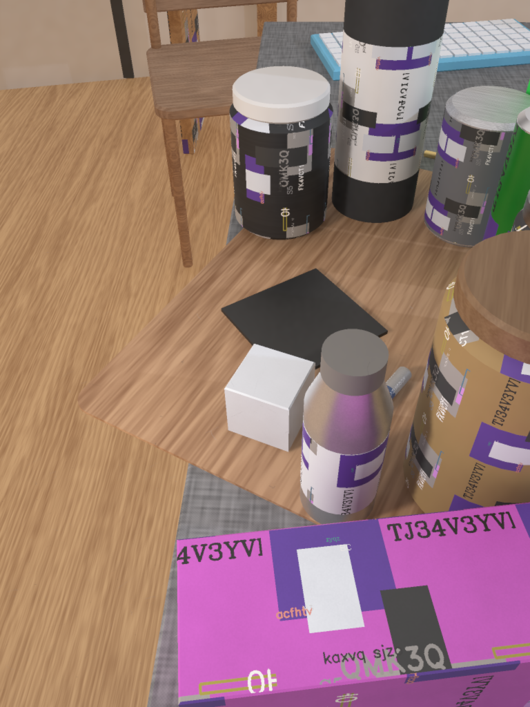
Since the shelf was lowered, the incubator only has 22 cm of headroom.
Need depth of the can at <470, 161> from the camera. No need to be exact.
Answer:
48 cm
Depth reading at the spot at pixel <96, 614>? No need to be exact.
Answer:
108 cm
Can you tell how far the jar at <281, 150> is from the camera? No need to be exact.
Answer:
48 cm
